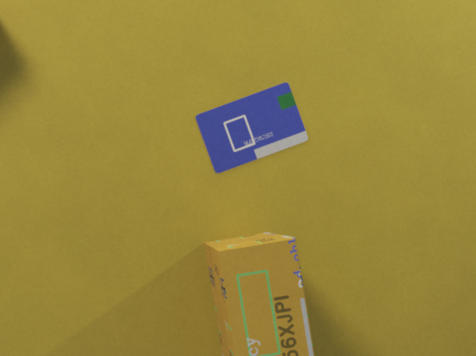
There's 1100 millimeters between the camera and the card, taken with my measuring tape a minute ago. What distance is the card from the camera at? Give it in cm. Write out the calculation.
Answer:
Distance from the camera = 110.0 cm (your figure)
Answer: 110.0 cm
